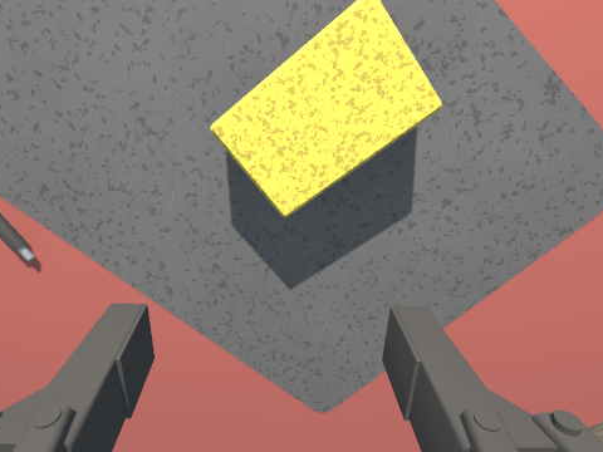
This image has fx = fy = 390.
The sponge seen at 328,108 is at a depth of 7 inches.
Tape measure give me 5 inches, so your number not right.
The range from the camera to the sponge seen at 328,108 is 5 inches.
